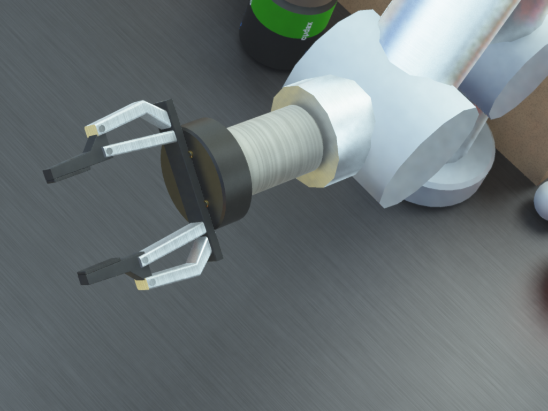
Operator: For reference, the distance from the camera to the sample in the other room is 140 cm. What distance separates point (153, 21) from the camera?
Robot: 141.8 cm.
